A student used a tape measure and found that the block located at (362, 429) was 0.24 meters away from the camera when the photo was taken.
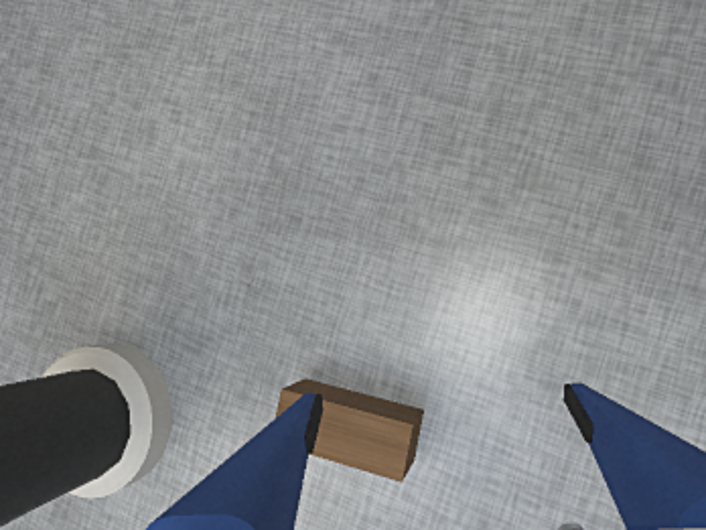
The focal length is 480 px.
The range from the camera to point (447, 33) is 0.26 meters.
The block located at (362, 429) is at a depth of 0.24 meters.
